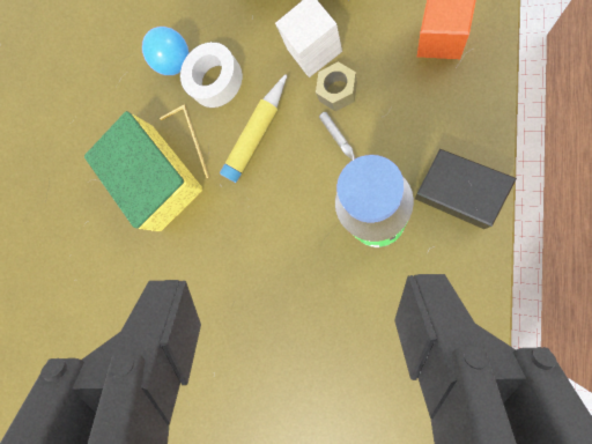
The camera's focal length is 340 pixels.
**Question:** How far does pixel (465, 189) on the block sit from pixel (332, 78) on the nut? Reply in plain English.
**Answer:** The distance is about 14.8 centimeters.

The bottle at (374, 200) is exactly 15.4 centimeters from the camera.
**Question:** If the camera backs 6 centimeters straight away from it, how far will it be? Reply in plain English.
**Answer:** That would be 21.4 centimeters.

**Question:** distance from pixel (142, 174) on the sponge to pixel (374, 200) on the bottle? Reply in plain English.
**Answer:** 23.2 centimeters

